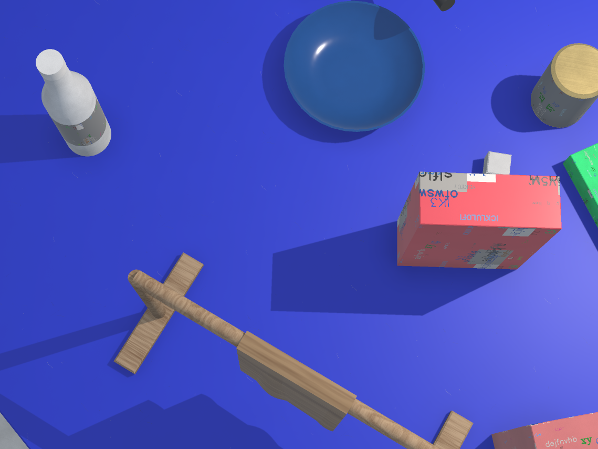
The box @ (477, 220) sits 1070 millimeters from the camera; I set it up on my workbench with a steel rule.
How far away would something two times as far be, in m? 2.14
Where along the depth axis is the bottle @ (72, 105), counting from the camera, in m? 1.149
